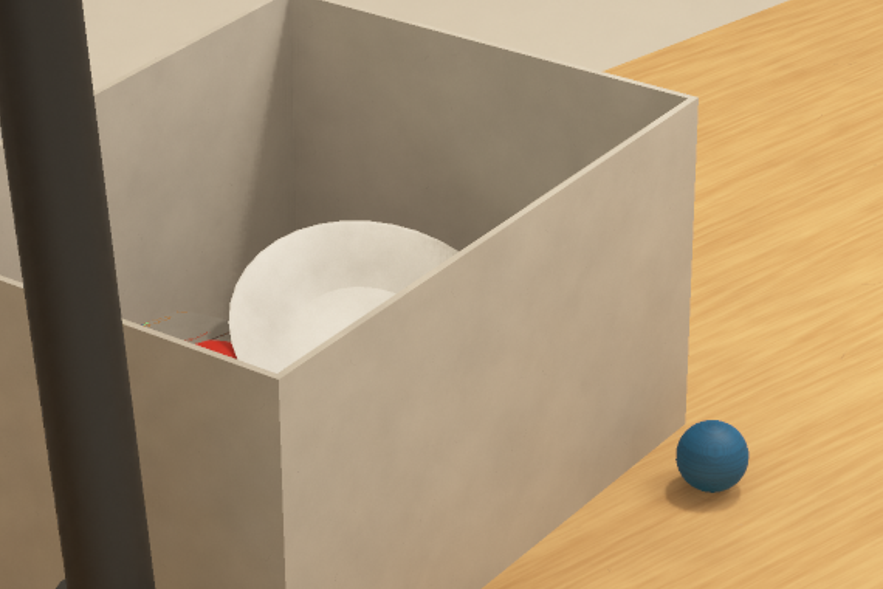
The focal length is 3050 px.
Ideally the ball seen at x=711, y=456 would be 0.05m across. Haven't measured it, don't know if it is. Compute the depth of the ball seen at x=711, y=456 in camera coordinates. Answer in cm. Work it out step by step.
Actual size ≈ 4.1 cm
Edges: (676, 456), (747, 456)
Apparent size = 747 − 676 = 71 px
Depth = focal length × actual size / apparent size = 3050 × 4.1 / 71 = 176.1 cm
